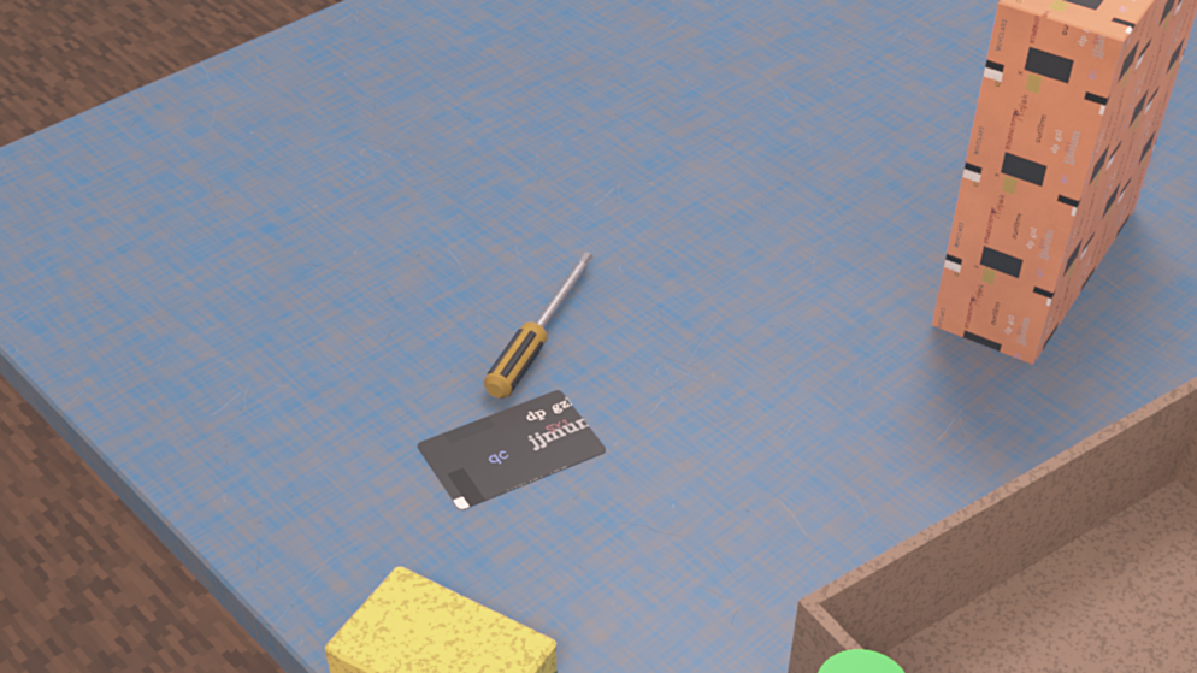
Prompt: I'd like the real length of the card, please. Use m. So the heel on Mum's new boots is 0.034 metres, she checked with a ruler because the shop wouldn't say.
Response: 0.085

